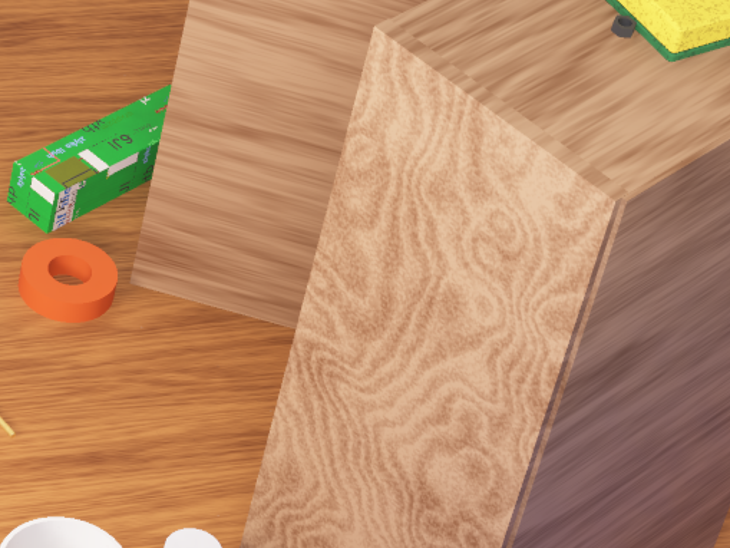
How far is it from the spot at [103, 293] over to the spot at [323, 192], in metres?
Approximately 0.2 metres.
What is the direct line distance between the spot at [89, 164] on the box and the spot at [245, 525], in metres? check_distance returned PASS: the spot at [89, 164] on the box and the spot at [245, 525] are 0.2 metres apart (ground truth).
0.2 metres.
